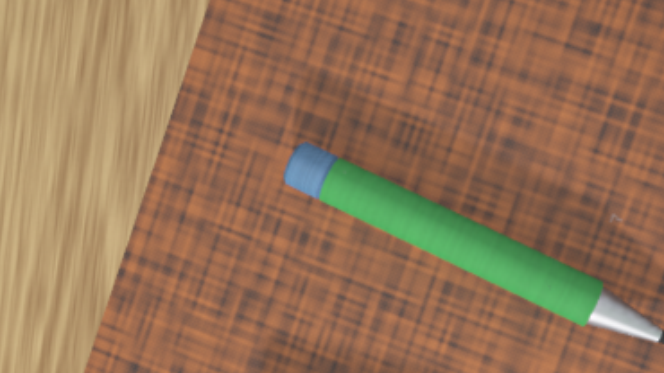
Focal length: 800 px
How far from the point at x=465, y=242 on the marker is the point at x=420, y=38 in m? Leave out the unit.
0.059
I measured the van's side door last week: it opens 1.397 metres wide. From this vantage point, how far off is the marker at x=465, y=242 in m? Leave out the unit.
0.208
